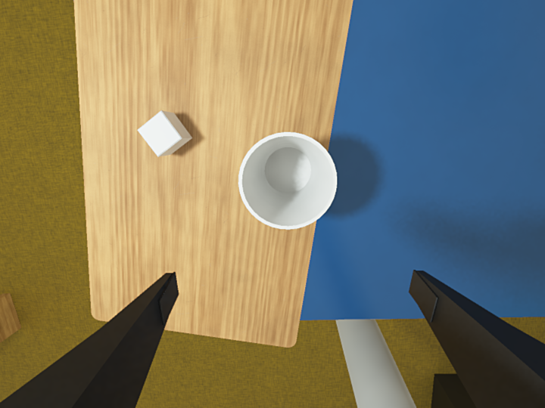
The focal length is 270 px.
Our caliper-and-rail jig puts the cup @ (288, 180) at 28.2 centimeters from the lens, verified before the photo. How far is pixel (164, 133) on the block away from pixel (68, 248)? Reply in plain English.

As the crow flies, pixel (164, 133) on the block to pixel (68, 248) is 95.6 centimeters.

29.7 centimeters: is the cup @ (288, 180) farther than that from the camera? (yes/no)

No

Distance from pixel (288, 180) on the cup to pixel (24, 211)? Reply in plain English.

The Euclidean distance from pixel (288, 180) on the cup to pixel (24, 211) measures 107.3 centimeters.

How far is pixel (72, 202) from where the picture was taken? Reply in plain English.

The z-distance from the camera to pixel (72, 202) is 90.8 centimeters.

